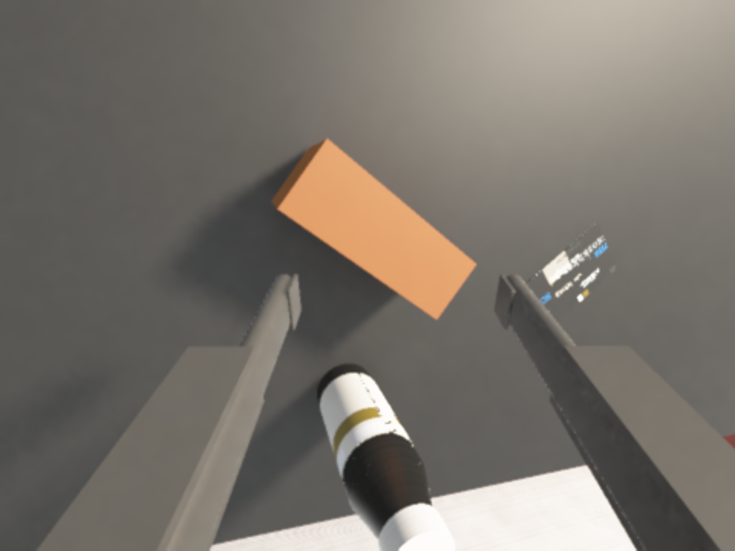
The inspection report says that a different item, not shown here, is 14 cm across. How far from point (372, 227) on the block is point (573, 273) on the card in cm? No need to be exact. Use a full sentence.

The straight-line distance between point (573, 273) on the card and point (372, 227) on the block is 22 cm.

